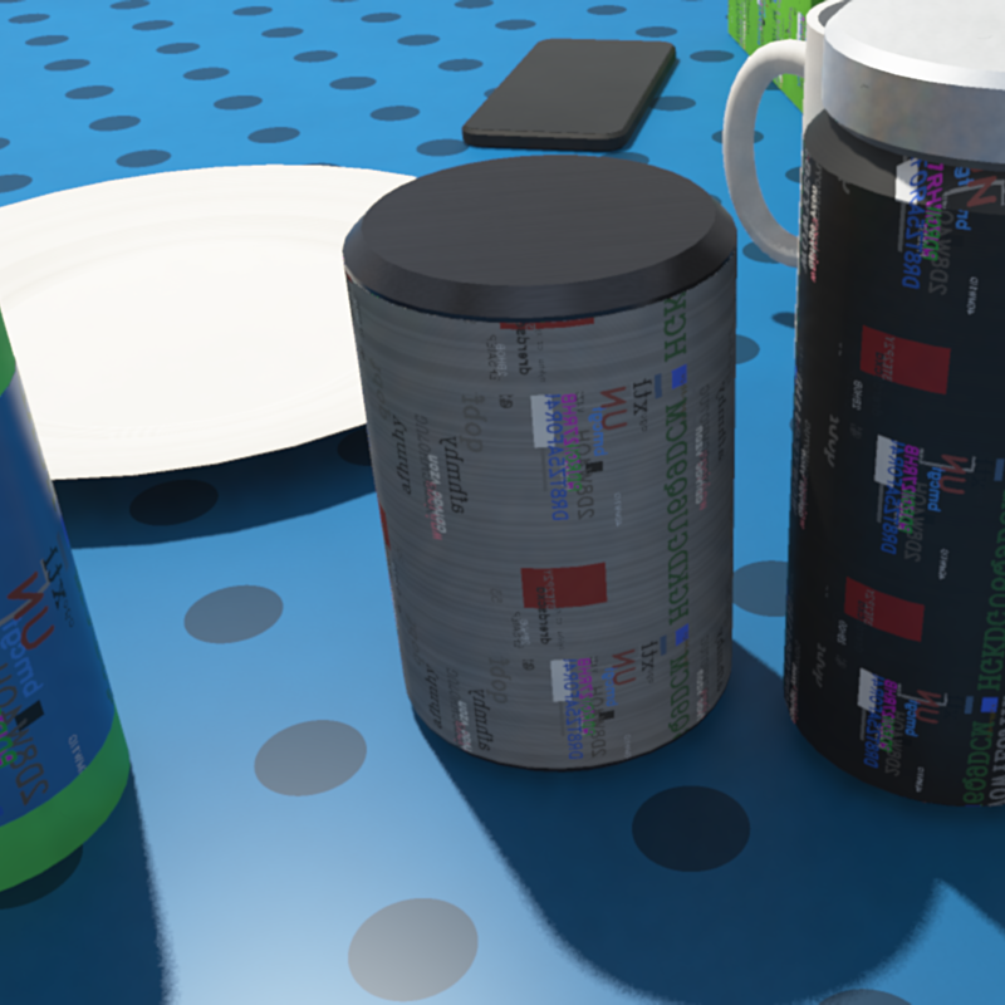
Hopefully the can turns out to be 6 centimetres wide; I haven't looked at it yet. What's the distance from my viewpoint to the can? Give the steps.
Physical span ≈ 7.0 cm
Opposite edges: (372, 463), (734, 463)
Span in the image = 734 - 372 = 362 px
Focal length ≈ 1430 px
Depth = focal length · physical span / span in the image = 1430 · 7.0 / 362 = 27.7 cm
